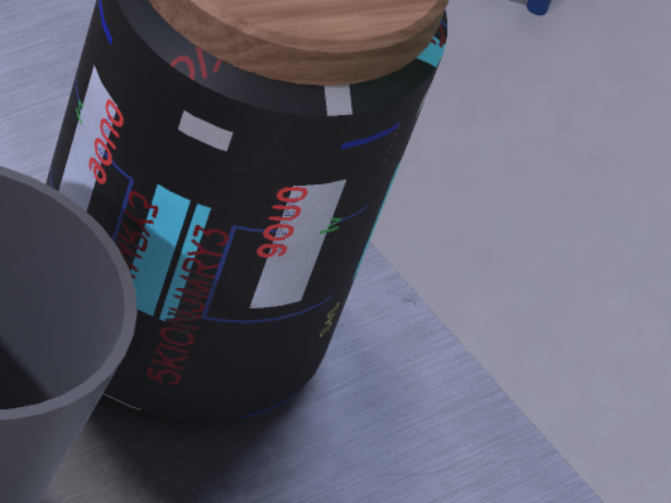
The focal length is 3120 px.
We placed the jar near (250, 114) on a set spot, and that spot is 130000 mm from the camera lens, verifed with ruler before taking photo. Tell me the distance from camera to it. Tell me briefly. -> I think there's been a mix-up: it looks like 758 mm, not 130000 mm.
